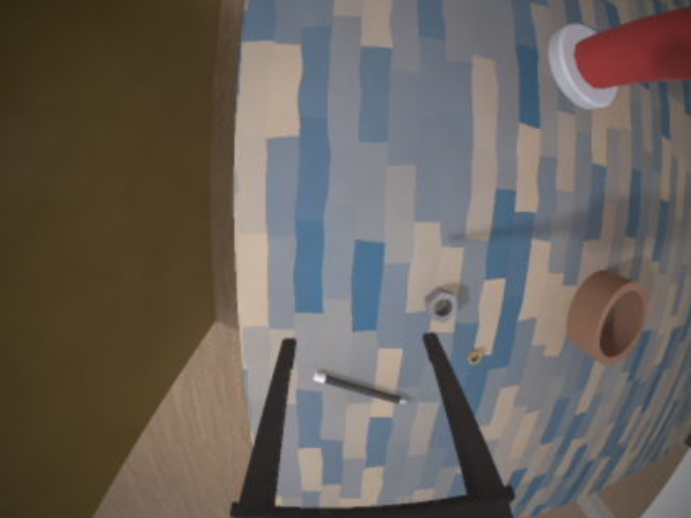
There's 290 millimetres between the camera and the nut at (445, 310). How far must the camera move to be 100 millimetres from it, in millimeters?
190 millimetres
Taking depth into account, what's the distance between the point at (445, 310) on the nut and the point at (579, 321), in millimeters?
157 millimetres
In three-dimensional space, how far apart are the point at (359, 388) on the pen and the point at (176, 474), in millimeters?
1853 millimetres
